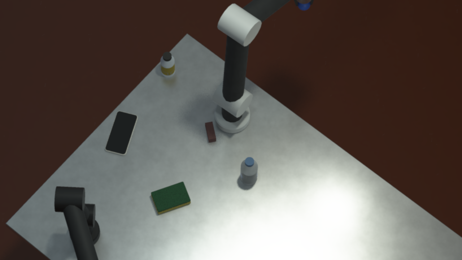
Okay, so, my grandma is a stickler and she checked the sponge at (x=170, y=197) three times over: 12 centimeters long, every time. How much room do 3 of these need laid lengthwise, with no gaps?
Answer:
36 centimeters
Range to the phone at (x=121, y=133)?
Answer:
568 centimeters
